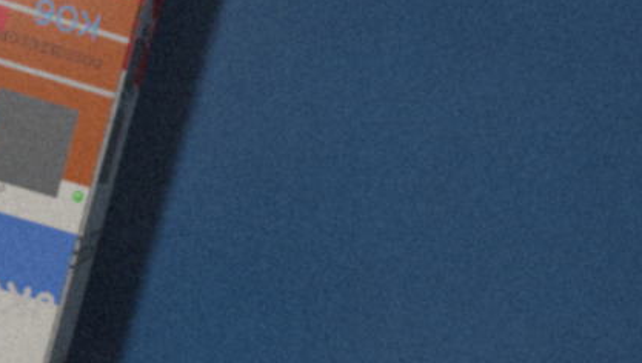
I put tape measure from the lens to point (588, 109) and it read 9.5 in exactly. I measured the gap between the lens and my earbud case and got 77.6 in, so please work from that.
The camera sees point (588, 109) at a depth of 9.5 in.
